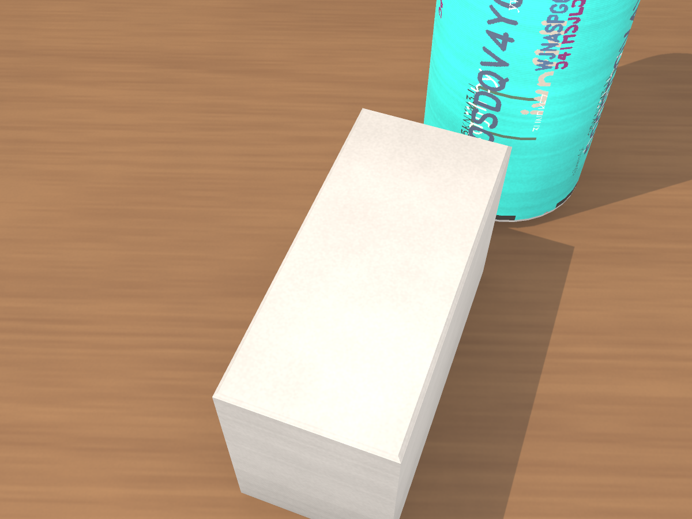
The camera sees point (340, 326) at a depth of 17.3 cm.
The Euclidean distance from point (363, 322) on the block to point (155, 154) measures 13.7 cm.
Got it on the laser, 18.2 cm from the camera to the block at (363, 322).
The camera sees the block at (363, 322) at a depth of 18.2 cm.
